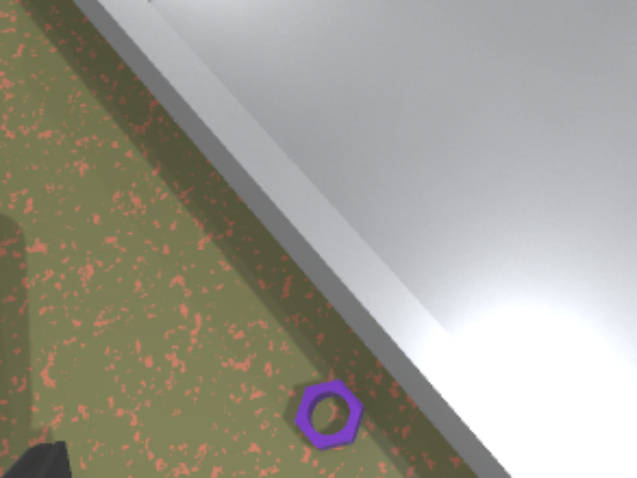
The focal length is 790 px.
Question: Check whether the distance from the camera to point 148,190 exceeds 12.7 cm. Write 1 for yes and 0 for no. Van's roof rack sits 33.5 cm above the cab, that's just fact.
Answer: 1

